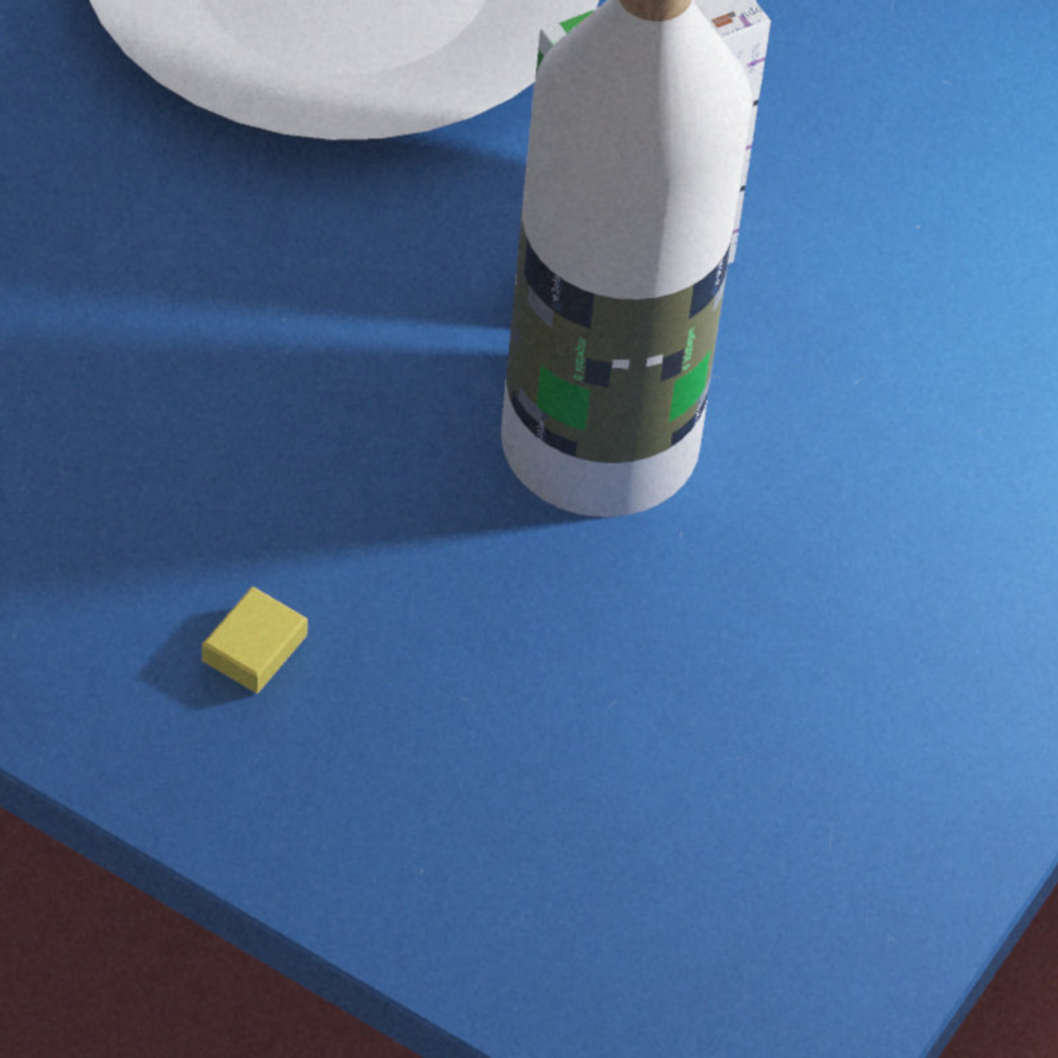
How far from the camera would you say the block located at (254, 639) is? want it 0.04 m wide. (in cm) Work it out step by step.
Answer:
Real size: about 4.0 cm
Edge pixels: (226, 673), (283, 605)
Apparent size = sqrt((283 - 226)^2 + (673 - 605)^2) = 89 px
Focal length: about 4990 px
Distance from the camera = focal length * real size / apparent size = 4990 * 4.0 / 89 = 224.3 cm
